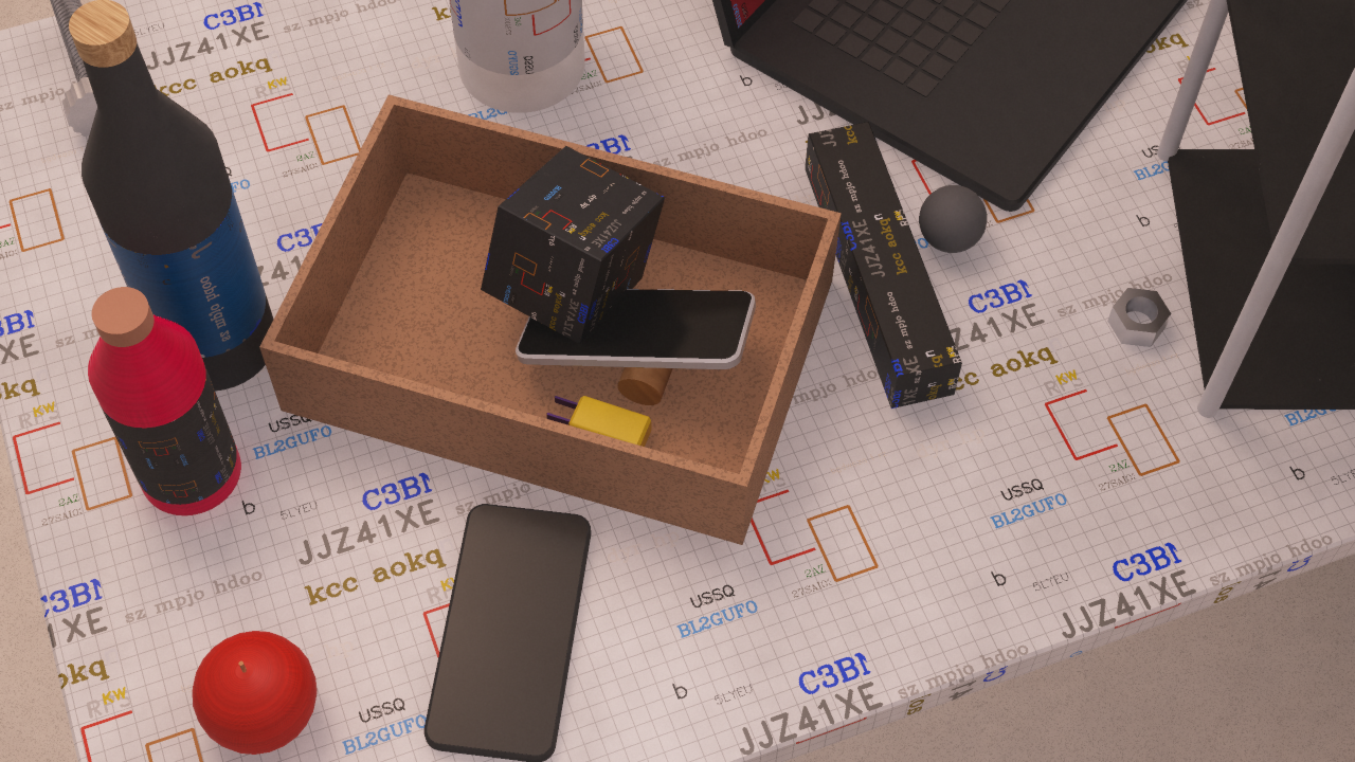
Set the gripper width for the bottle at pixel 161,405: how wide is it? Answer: About 6 cm.
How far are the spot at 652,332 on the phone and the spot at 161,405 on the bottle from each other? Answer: About 29.7 cm.
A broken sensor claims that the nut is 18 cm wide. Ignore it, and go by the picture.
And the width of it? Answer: About 3.3 cm.
